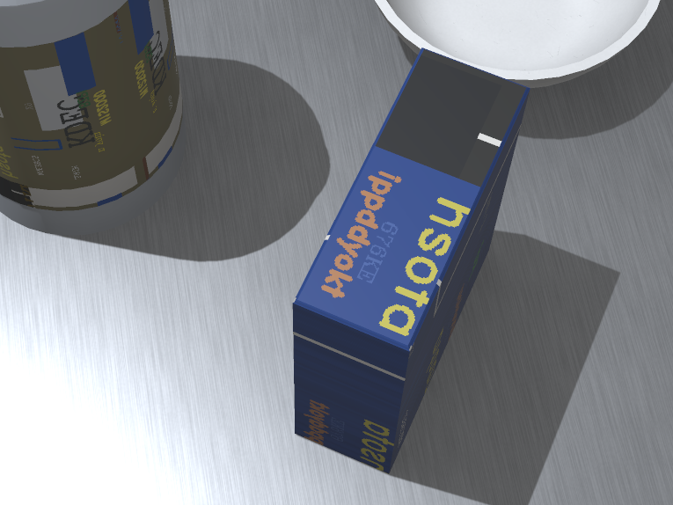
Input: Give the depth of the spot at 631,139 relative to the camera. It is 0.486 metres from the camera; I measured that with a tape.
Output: 0.486 metres
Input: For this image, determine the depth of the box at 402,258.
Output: 0.356 metres
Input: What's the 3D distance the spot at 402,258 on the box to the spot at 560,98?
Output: 0.159 metres
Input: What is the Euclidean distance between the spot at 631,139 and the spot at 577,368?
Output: 0.086 metres
